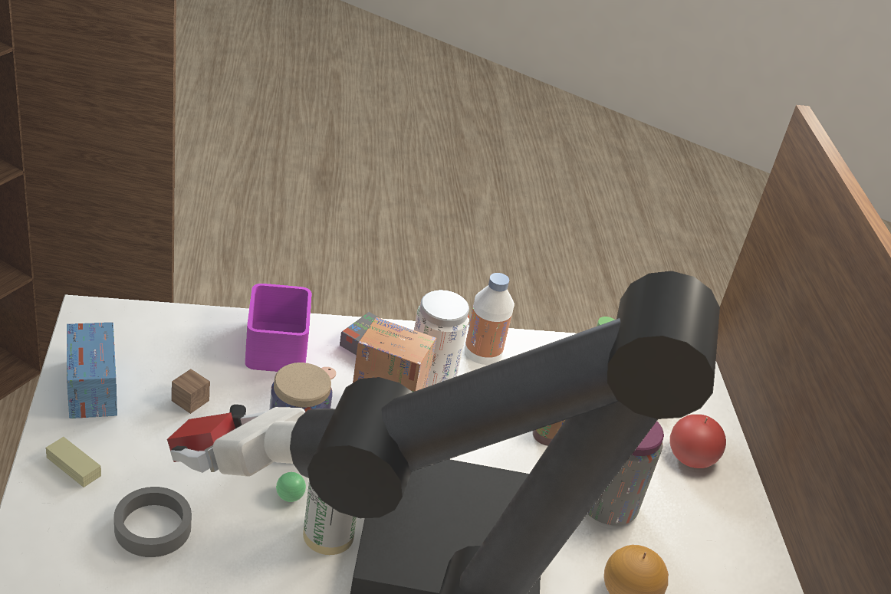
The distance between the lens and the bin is 1.84 m.
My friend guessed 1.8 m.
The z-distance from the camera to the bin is 1.84 m.
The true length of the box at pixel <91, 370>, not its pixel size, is 0.14 m.
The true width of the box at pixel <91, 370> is 0.06 m.
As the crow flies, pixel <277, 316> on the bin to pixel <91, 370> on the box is 0.34 m.
